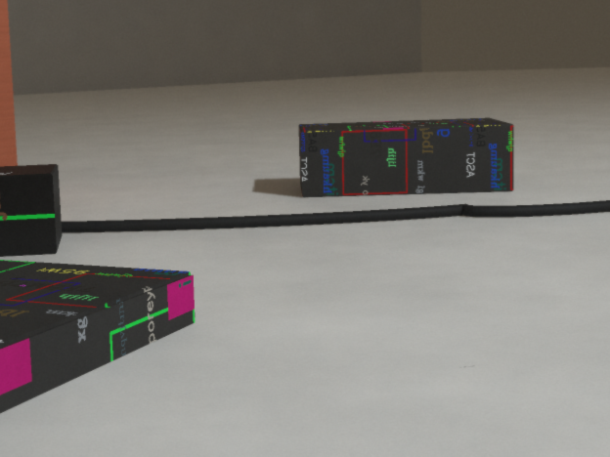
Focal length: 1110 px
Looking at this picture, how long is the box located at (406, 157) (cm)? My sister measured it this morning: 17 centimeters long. 17 centimeters
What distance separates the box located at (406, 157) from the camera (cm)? 89 centimeters
